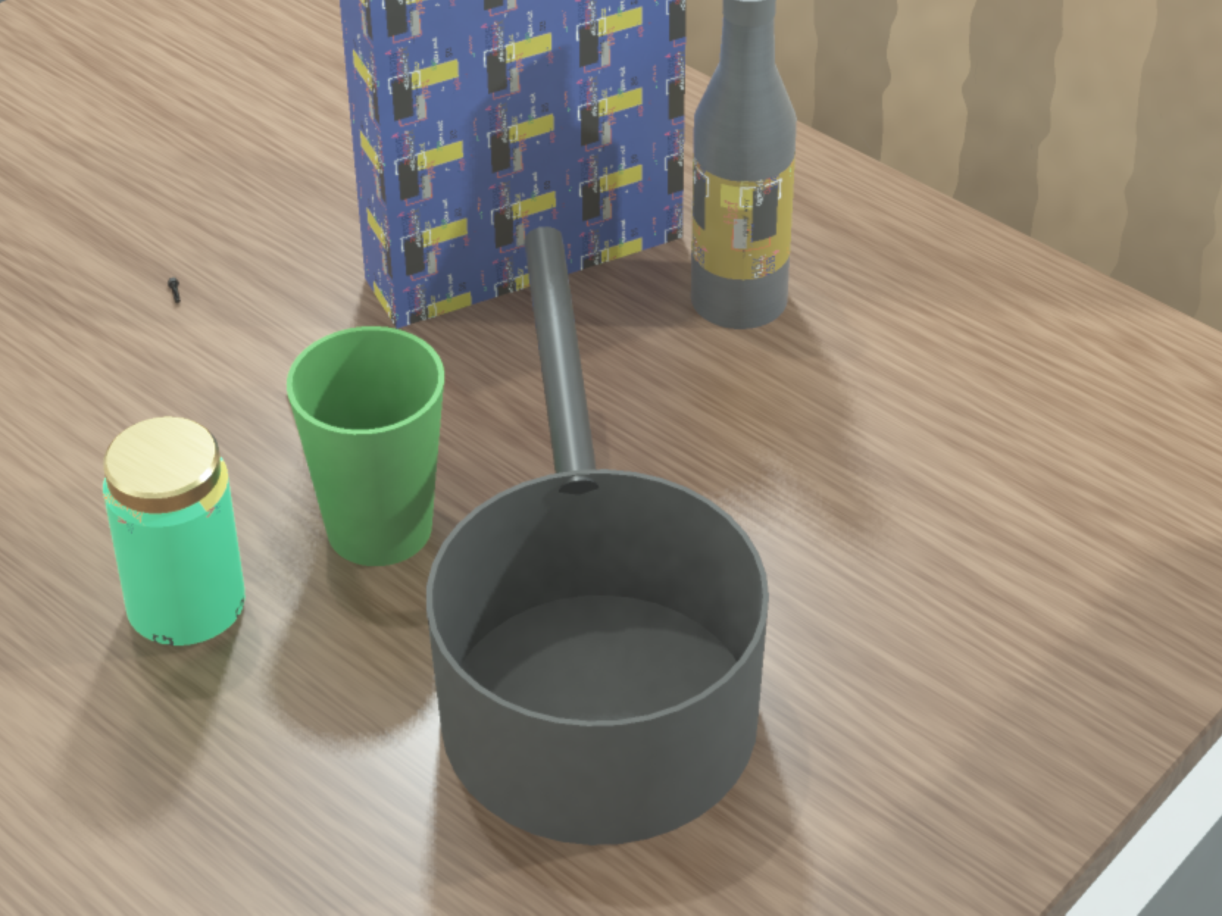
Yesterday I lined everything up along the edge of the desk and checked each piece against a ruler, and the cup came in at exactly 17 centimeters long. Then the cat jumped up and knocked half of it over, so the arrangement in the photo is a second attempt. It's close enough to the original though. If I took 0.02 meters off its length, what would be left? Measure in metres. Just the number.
0.15
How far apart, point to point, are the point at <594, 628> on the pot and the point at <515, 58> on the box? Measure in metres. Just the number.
0.43
